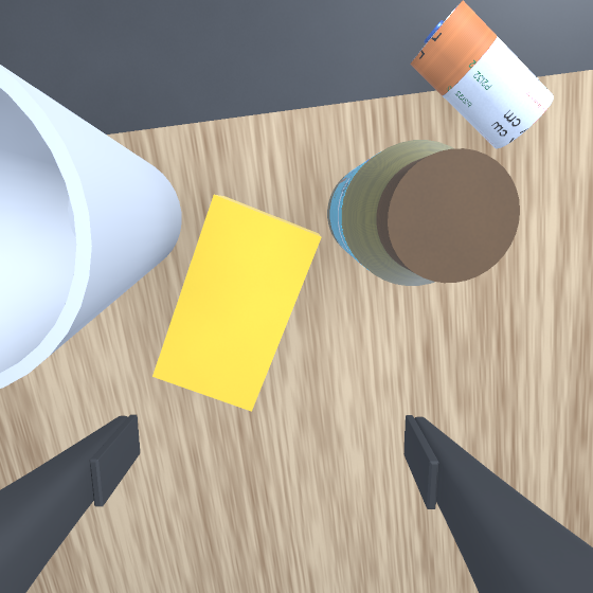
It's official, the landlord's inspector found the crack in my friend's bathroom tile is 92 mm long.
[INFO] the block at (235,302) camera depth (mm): 167
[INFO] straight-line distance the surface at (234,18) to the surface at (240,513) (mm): 236
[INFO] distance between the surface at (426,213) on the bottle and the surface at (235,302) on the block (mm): 95
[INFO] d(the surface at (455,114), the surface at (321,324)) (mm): 110
